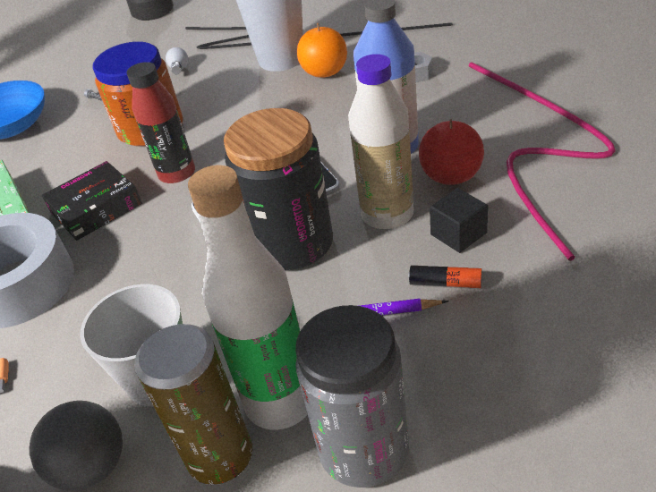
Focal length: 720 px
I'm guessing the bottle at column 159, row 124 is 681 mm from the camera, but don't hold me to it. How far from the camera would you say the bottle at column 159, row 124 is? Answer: around 776 mm
